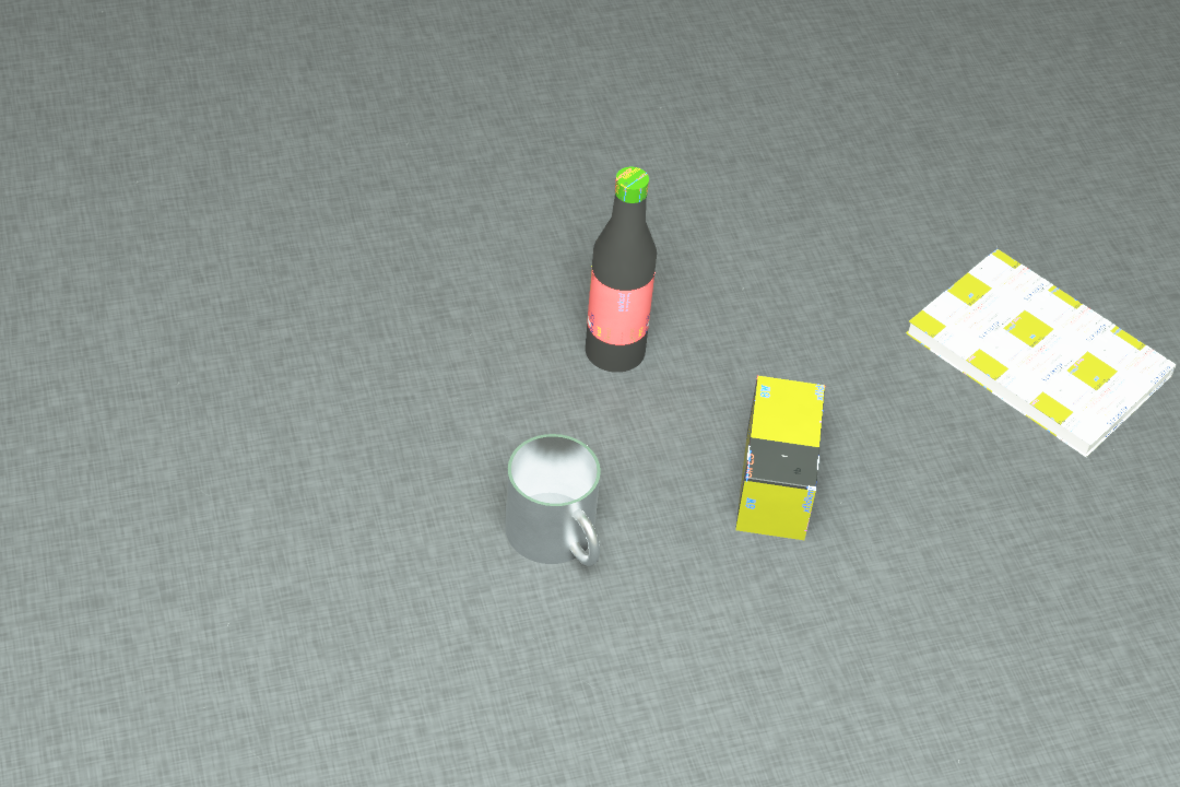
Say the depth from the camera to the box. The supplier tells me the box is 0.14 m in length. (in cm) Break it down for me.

True span ~ 14.0 cm (your figure)
Edges: (772, 535), (791, 381)
Span in pixels = sqrt((791 - 772)**2 + (535 - 381)**2) = 155 px
Focal length ~ 2020 px
Distance = focal length * true span / span in pixels = 2020 * 14.0 / 155 = 182.5 cm
